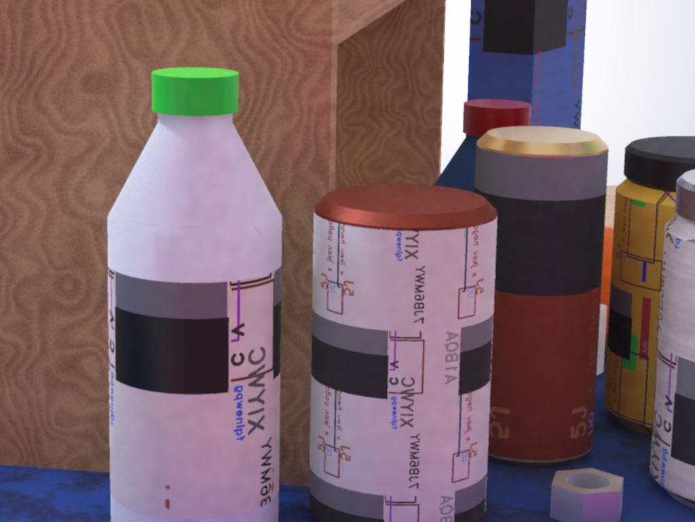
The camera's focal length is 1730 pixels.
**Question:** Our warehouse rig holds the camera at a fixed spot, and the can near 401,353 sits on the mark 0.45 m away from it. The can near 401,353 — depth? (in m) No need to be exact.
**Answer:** 0.45 m

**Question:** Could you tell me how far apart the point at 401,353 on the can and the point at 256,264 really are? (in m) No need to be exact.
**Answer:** Approximately 0.04 m

